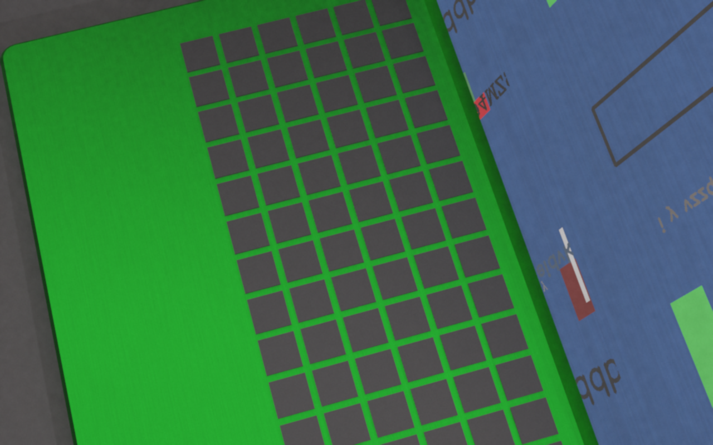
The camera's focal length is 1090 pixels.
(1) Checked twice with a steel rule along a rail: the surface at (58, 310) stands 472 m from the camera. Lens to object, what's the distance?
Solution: It looks closer to 472 mm, so I'd double-check that 472 m.
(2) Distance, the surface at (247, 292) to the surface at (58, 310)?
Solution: Roughly 82 mm.
